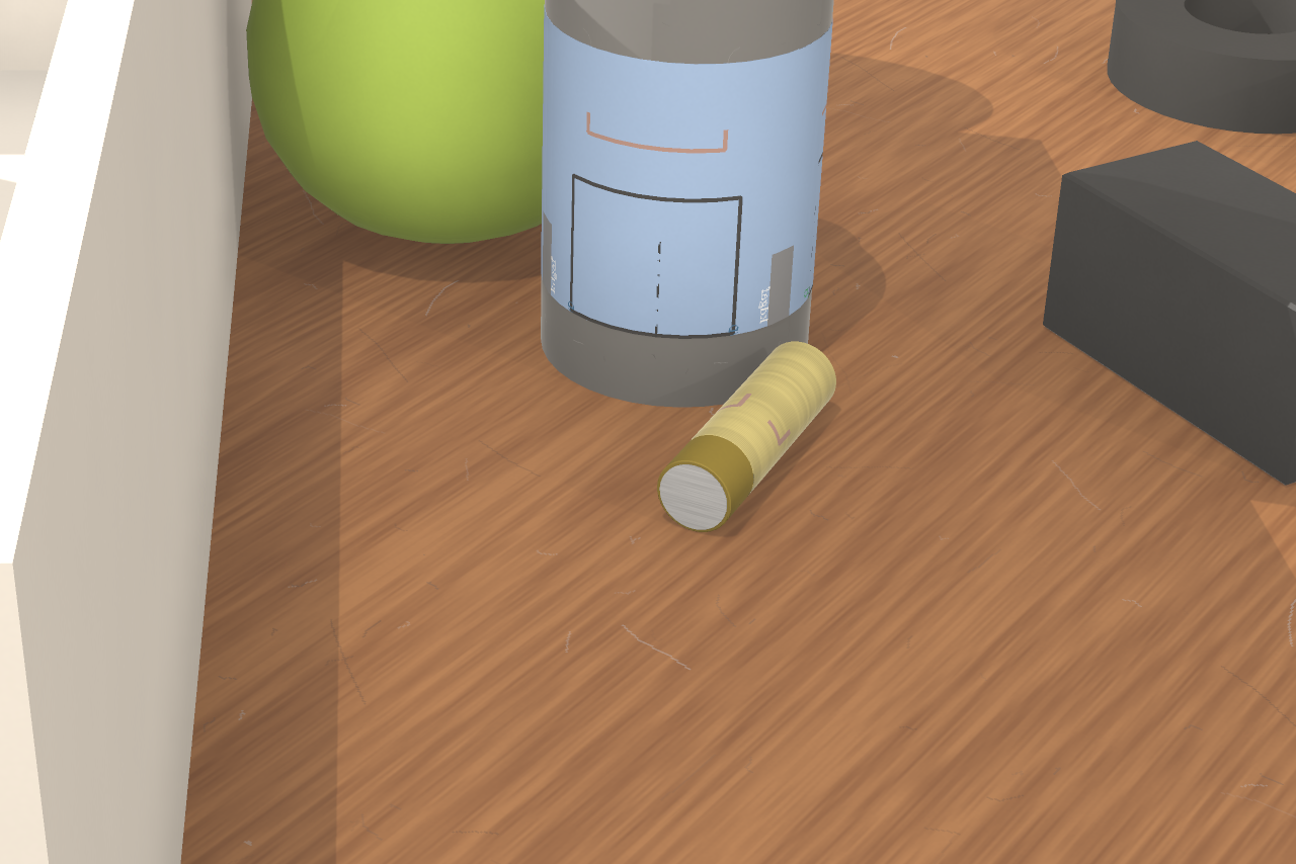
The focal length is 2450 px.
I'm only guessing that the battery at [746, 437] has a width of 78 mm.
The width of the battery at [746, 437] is 14 mm.
